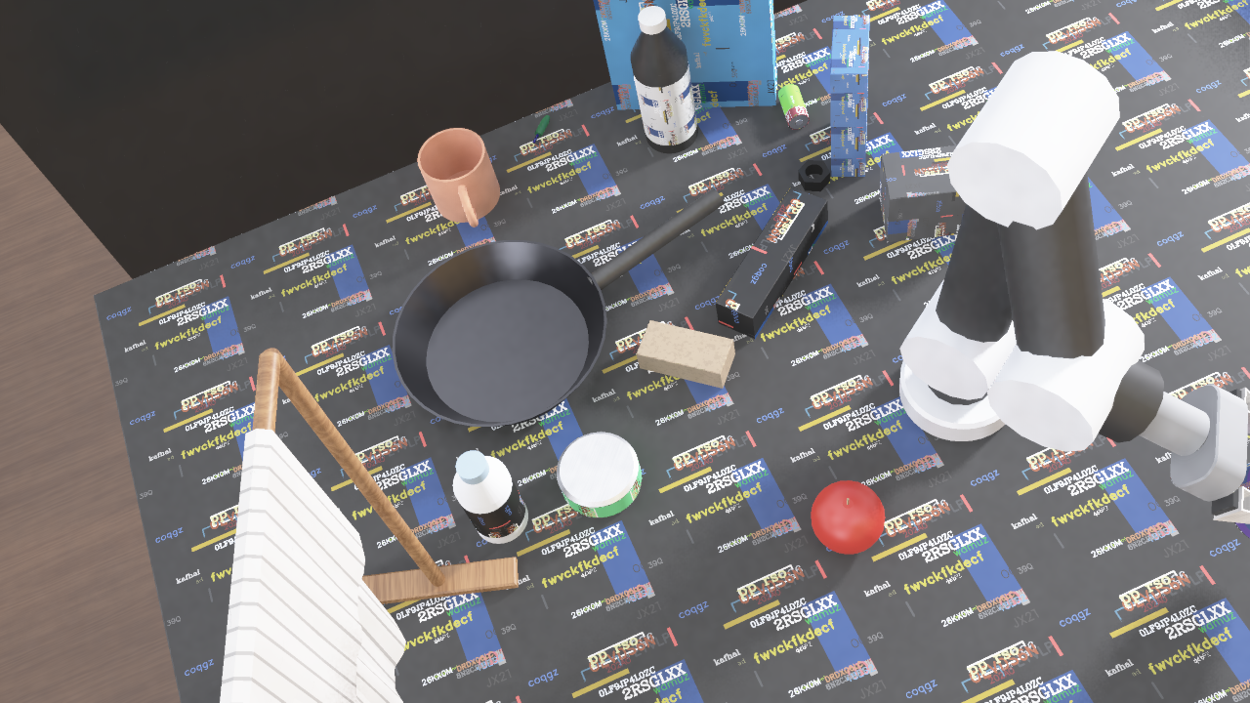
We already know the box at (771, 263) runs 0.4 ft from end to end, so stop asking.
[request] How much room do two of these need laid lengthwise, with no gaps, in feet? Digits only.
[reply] 0.8
